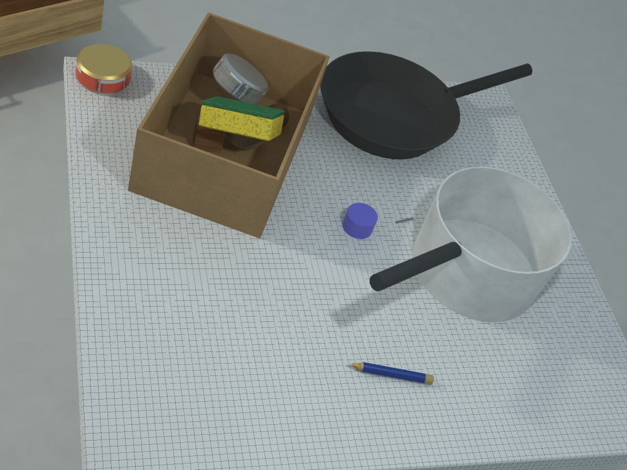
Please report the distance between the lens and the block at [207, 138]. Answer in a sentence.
The depth is 1.43 m.
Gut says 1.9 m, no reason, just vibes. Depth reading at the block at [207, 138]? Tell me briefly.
1.43 m or so.
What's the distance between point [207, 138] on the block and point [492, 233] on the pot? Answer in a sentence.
It's about 0.46 m.
